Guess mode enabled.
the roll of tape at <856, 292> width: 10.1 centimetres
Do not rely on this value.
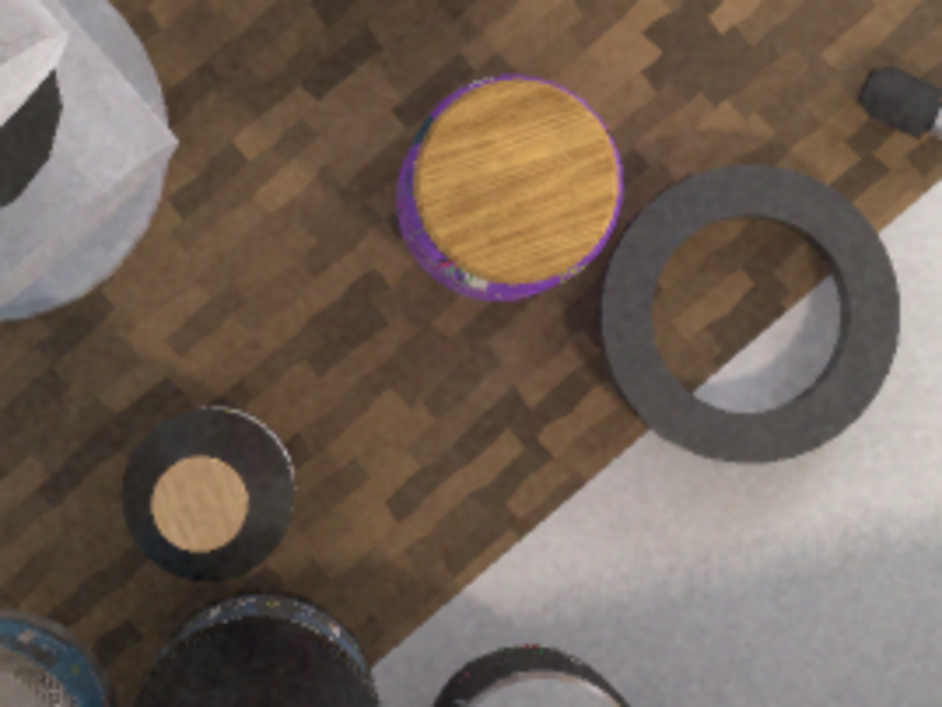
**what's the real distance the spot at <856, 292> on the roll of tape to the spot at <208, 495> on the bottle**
~32.6 centimetres

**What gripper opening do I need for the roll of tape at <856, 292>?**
Somewhere near 11.5 centimetres.

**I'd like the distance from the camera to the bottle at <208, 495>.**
The camera is 103.9 centimetres from the bottle at <208, 495>.

